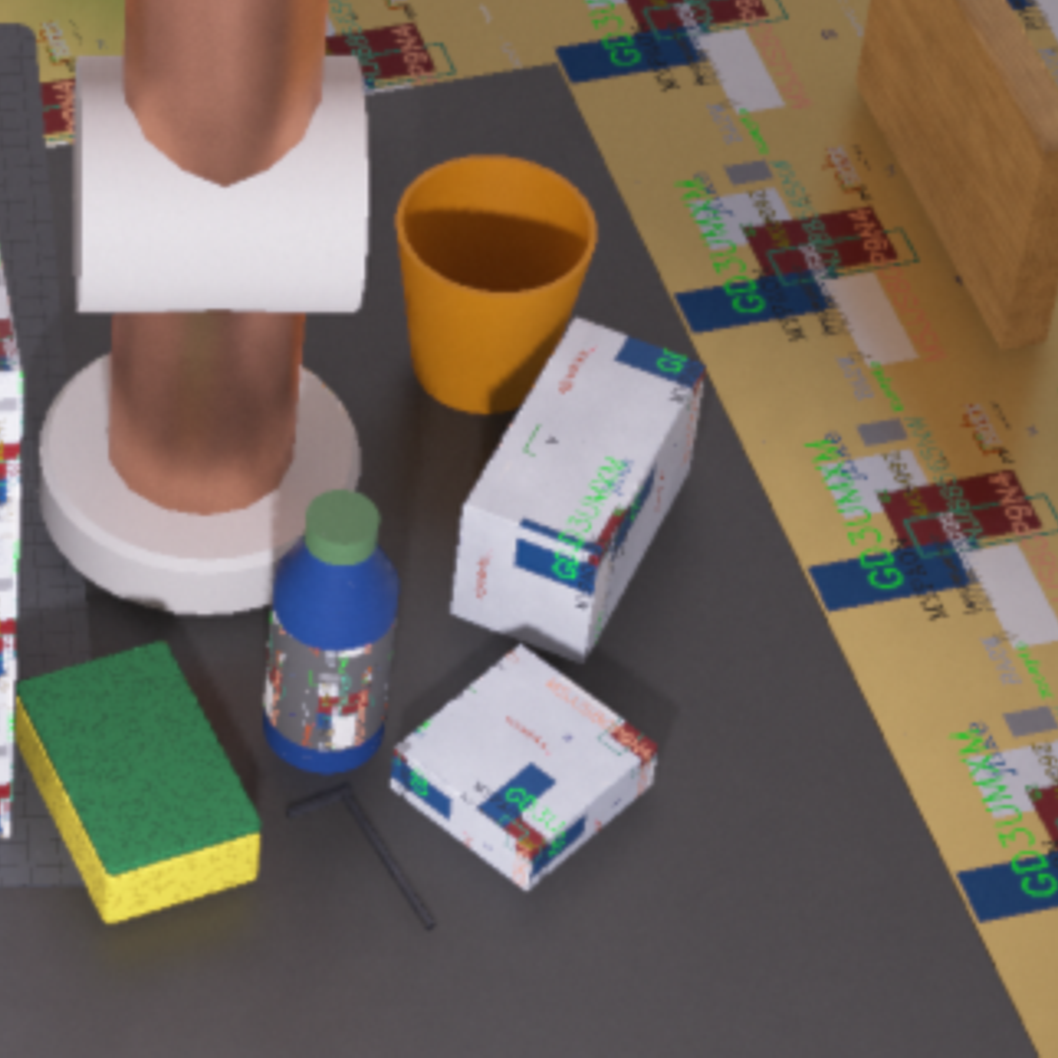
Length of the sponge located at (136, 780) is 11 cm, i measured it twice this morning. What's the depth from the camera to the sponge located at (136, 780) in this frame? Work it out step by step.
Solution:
Real size ≈ 11.0 cm (your figure)
Opposite edges: (83, 666), (193, 894)
Size in pixels = √((193 − 83)² + (894 − 666)²) = 253 px
Focal length ≈ 5020 px
Distance = focal length × real size ÷ size in pixels = 5020 × 11.0 ÷ 253 = 218.3 cm
